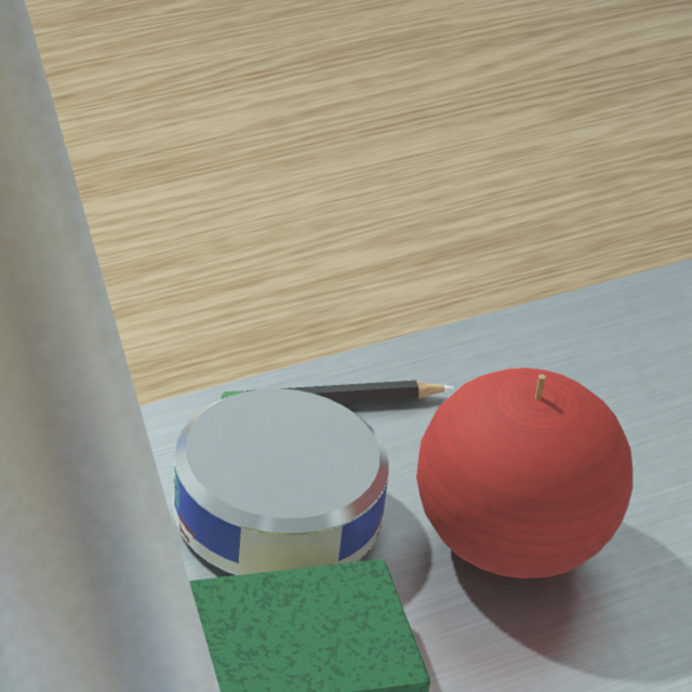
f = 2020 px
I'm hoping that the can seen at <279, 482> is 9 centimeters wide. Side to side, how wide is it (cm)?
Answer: 8.4 cm
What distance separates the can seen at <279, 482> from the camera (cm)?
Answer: 78.6 cm
